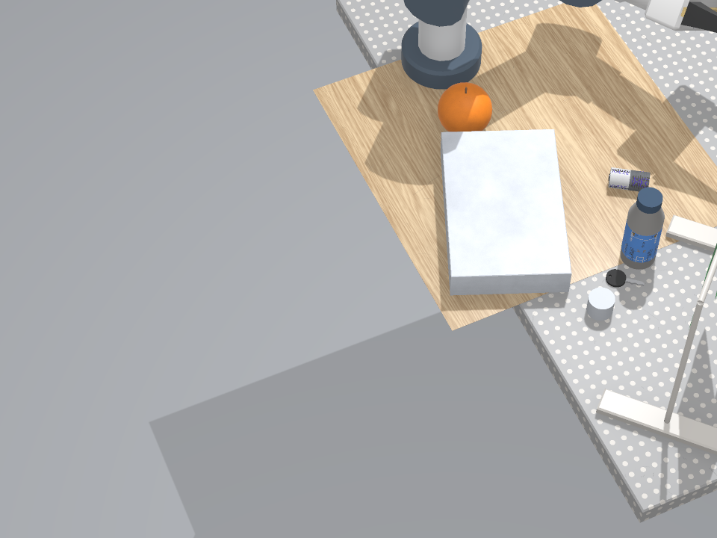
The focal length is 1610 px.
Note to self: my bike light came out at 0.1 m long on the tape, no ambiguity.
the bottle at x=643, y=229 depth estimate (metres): 1.91
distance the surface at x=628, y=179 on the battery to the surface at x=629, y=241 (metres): 0.12
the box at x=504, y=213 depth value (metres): 1.98
